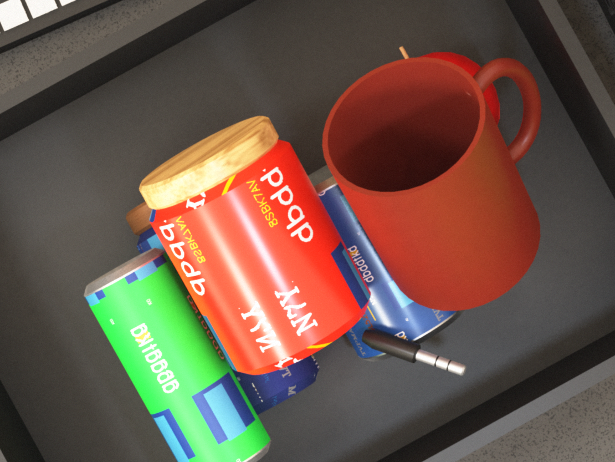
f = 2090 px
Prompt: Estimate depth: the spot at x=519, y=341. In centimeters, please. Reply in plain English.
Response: Roughly 127.7 centimetres from the viewpoint.

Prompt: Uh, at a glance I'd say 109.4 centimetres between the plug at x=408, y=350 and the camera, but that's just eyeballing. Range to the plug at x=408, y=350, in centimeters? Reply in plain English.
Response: Looks like 119.1 centimetres.

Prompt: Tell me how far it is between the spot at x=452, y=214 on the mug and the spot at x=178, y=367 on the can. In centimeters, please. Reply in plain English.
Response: Close to 19.4 centimetres.

